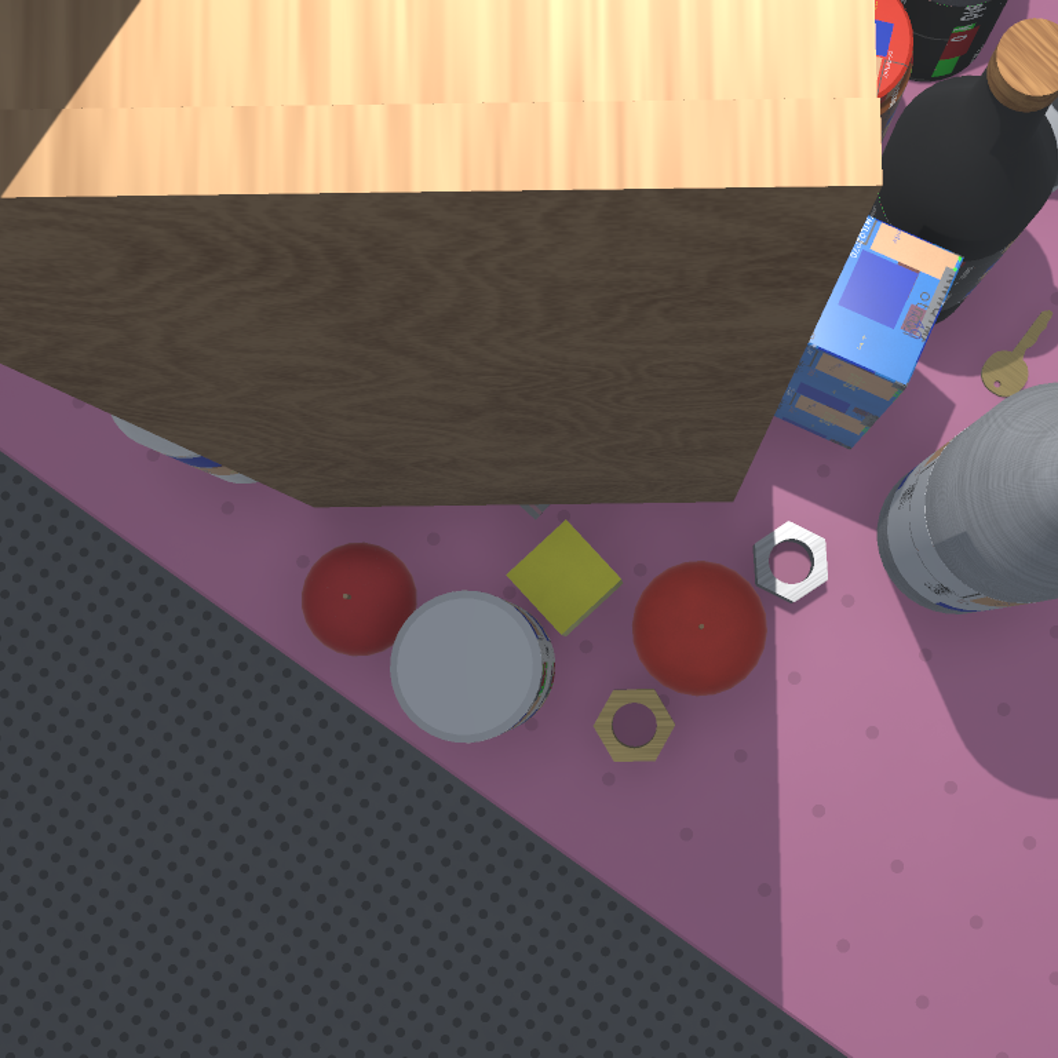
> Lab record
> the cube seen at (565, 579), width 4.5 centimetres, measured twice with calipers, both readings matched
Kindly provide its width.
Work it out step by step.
True size ≈ 4.5 cm, as given
So the width is 4.5 cm.
